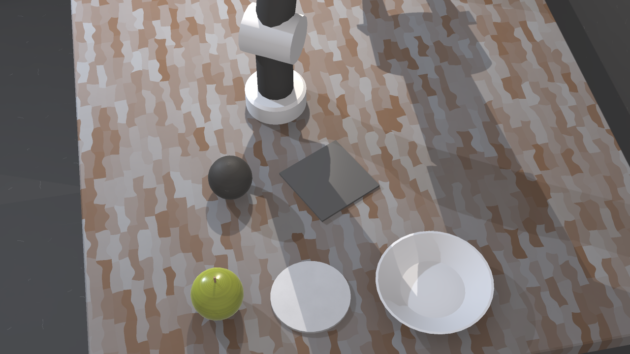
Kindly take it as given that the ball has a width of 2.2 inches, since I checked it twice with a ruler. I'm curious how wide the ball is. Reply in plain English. The stated value is 2.2 inches.
